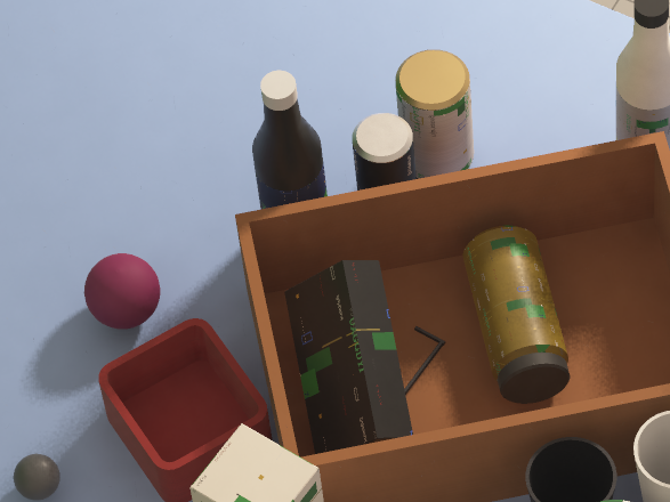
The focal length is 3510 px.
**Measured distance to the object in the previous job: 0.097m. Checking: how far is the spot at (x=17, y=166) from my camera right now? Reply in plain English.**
The distance between the lens and the spot at (x=17, y=166) is 3.22m.

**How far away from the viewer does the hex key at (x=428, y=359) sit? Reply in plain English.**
The depth of the hex key at (x=428, y=359) is 3.07m.

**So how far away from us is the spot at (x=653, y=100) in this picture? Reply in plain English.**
Along the camera's viewing axis, the spot at (x=653, y=100) is 3.06m out.

